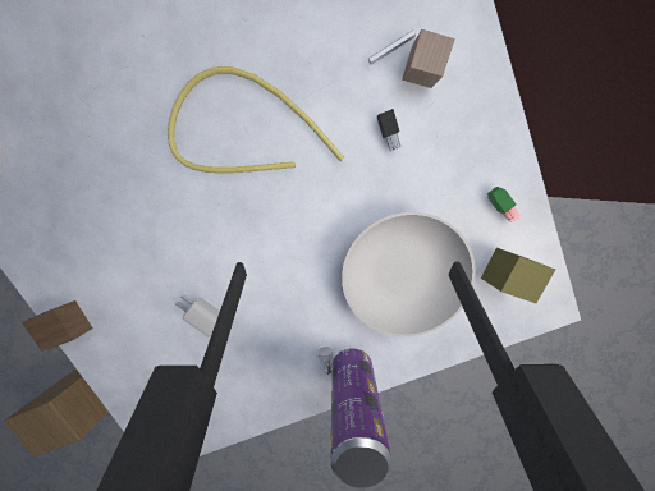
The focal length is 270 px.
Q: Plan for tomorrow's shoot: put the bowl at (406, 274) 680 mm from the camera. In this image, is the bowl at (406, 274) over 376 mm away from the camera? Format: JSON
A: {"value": false}
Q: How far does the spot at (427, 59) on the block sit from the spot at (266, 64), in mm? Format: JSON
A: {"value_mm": 160}
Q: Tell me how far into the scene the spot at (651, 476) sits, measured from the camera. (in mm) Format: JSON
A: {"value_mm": 1413}
